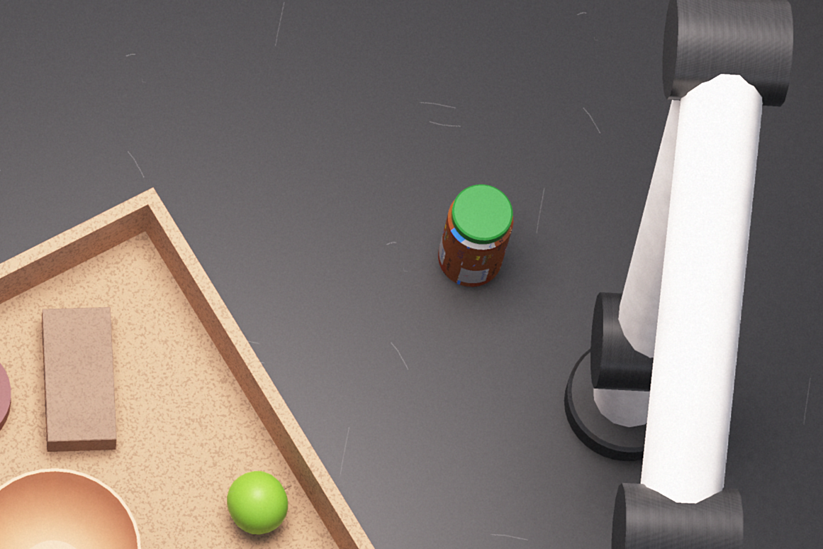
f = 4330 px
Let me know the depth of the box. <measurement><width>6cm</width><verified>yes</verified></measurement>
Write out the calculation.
True size = 6.0 cm (from the question)
Edge pixels: (44, 380), (113, 377)
Apparent size = √((113 - 44)² + (380 - 377)²) = 69 px
Distance = focal length · true size / apparent size = 4330 · 6.0 / 69 = 376.5 cm
